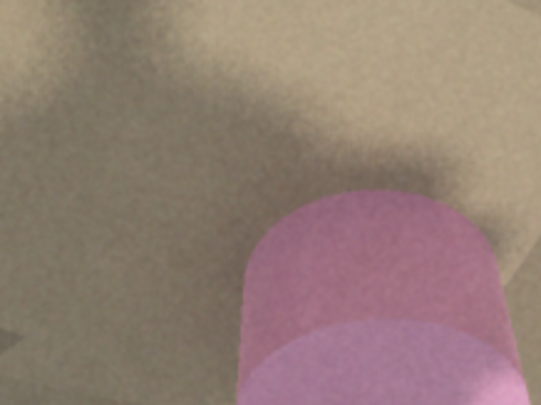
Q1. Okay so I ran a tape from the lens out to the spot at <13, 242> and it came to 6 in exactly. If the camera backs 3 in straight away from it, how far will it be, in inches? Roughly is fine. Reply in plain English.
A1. That comes to 9 in.

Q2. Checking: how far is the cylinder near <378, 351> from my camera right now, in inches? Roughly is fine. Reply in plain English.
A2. That's 5 in.

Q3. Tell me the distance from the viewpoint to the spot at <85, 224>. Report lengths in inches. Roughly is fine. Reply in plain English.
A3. Depth: 6 in.

